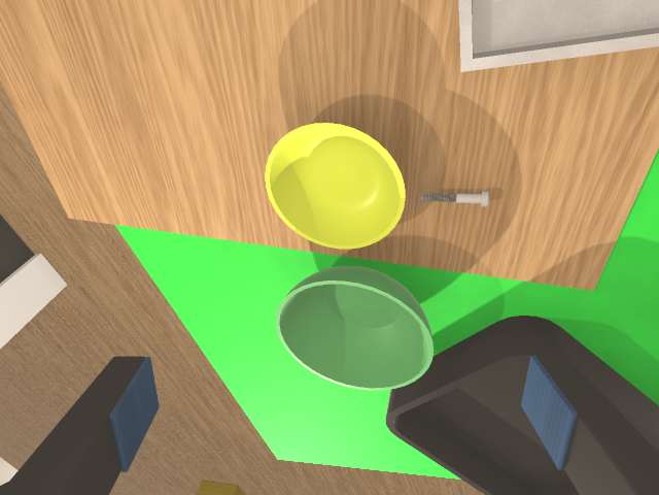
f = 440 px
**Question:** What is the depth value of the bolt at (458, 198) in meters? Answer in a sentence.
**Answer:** The bolt at (458, 198) sits 0.27 metres from the camera.

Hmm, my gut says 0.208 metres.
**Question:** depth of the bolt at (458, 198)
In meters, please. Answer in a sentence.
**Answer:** Relative to the camera, the bolt at (458, 198) sits at a depth of 0.27 metres.

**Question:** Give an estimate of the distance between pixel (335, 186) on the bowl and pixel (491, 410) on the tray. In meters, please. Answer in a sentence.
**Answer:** Between pixel (335, 186) on the bowl and pixel (491, 410) on the tray, the distance is 0.257 metres.

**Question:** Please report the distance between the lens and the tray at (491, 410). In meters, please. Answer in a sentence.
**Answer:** Measured from the camera, the tray at (491, 410) is 0.398 metres away.

